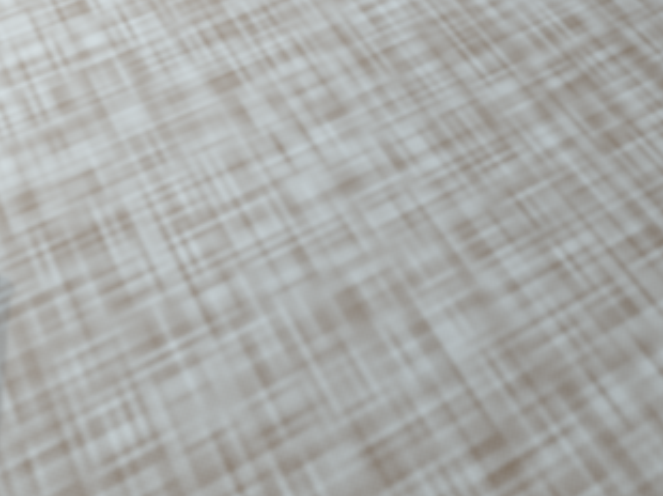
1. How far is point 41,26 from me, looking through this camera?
roughly 31.9 centimeters
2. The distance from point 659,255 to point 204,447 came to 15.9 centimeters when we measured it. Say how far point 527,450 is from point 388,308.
roughly 6 centimeters
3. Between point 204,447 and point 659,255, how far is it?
15.9 centimeters
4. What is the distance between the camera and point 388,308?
roughly 25 centimeters
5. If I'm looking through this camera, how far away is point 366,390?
roughly 23.7 centimeters
